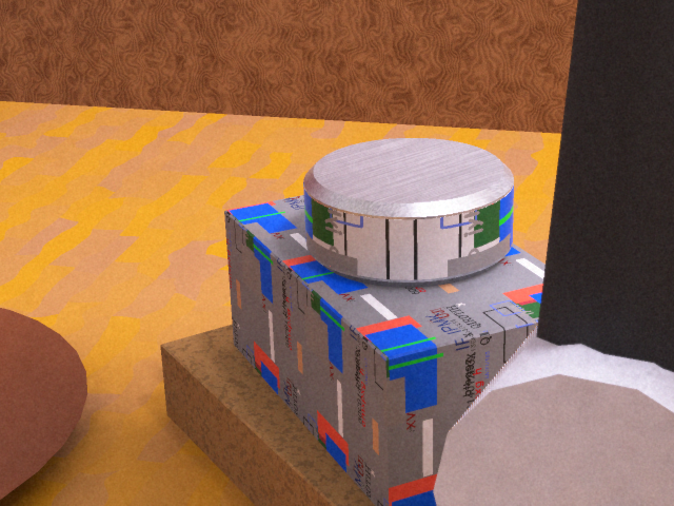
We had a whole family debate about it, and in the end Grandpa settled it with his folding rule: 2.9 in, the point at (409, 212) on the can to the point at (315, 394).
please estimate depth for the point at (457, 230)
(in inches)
approx. 16.9 in
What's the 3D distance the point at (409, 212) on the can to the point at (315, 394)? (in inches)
2.9 in
